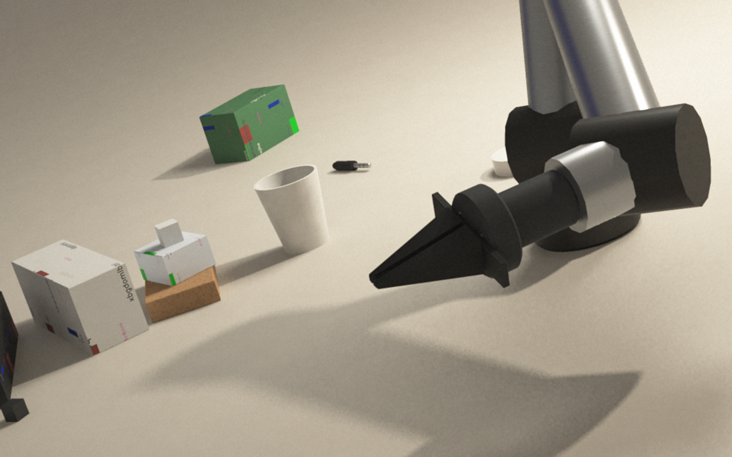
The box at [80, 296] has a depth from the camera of 162.8 centimeters.
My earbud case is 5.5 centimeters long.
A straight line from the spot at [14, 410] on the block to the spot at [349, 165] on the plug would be 64.9 centimeters long.
